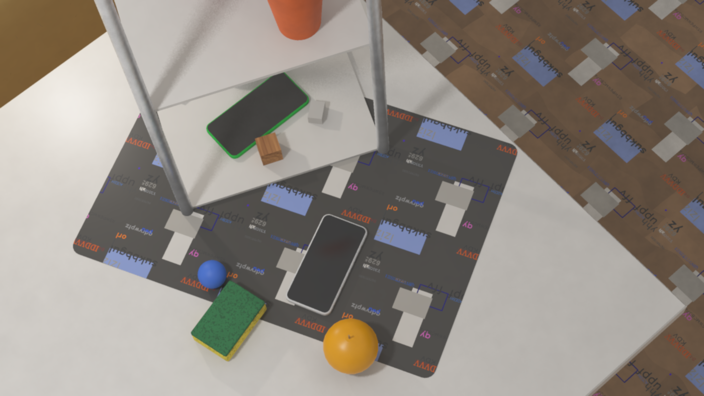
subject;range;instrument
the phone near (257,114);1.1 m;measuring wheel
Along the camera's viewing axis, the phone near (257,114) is 1.1 m out.
